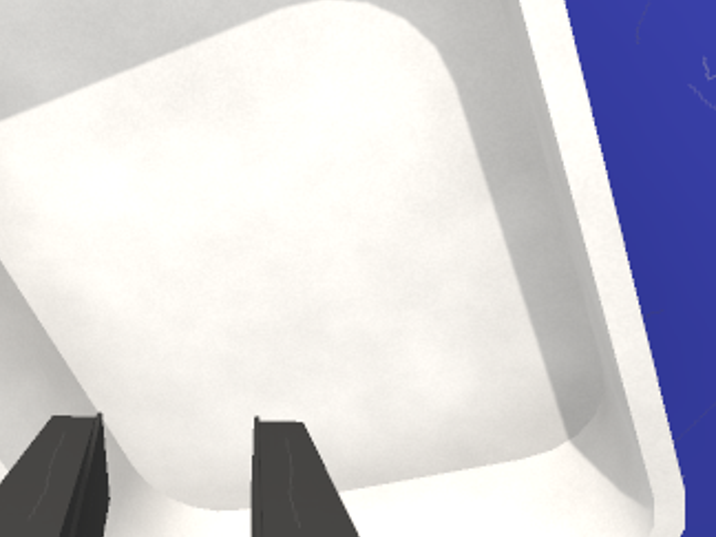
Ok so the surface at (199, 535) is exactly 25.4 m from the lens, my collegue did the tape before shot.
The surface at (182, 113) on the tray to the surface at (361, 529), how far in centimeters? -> approximately 13.4 cm
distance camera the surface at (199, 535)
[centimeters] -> I think there's been a mix-up: it looks like 25.4 cm, not 25.4 m.
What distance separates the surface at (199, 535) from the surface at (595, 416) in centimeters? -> approximately 12.5 cm
